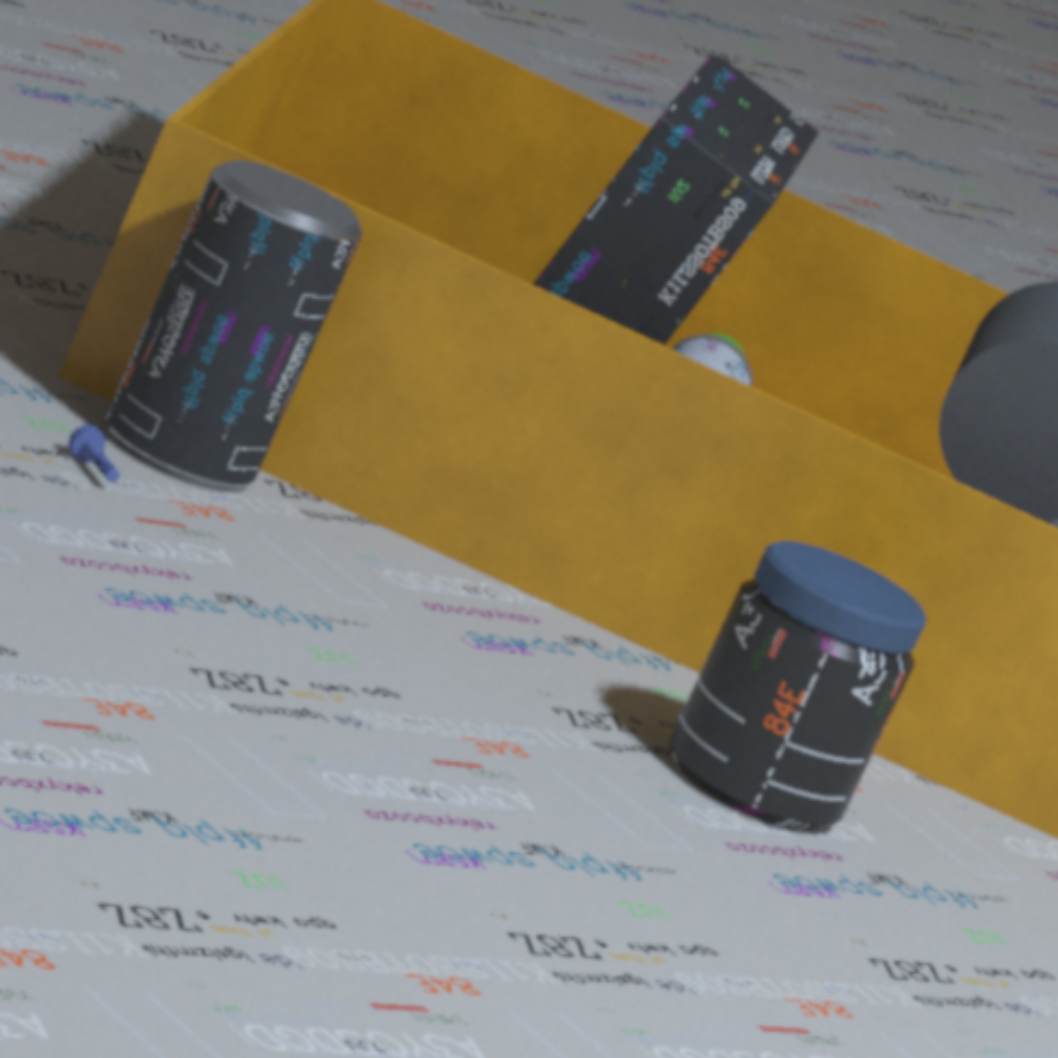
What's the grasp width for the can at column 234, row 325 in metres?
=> 0.07m
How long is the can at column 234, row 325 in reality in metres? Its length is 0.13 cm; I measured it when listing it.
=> It looks closer to 0.13m, so I'd double-check that 0.13 cm.
